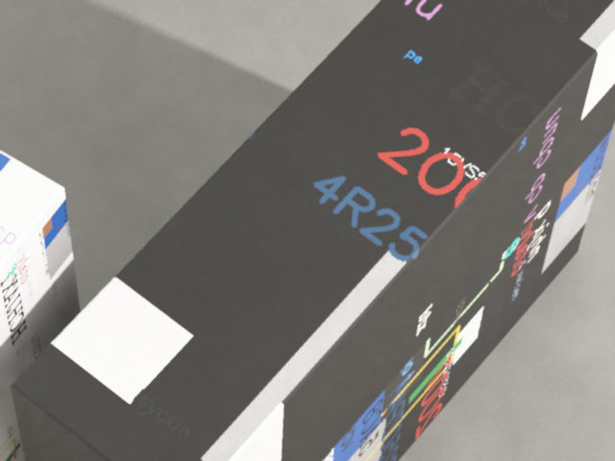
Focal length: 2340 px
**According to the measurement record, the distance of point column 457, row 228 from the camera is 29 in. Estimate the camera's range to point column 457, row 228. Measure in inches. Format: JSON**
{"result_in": 29}

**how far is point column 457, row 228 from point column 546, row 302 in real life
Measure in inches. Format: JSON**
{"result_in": 7.3}

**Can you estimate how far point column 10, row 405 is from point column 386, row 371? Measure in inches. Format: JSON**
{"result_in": 4.9}

